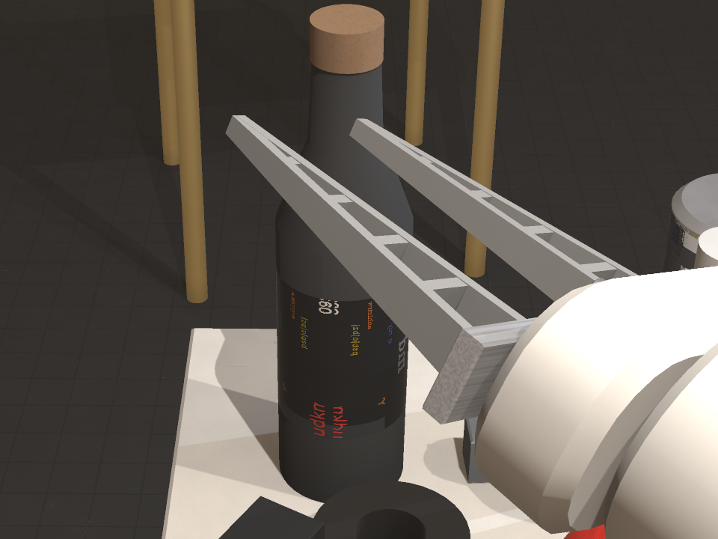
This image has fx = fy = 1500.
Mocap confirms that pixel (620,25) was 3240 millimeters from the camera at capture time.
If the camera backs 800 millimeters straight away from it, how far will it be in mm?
4040 millimeters
